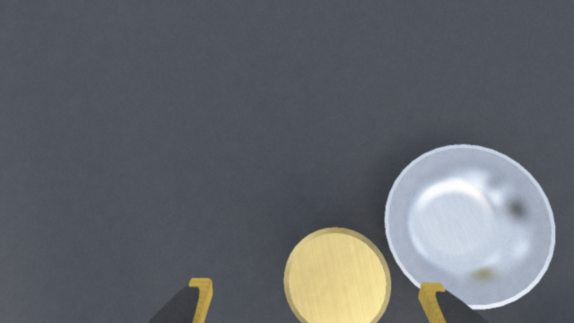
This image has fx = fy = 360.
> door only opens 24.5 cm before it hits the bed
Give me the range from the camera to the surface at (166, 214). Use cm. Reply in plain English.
I'd estimate 38.1 centimetres.
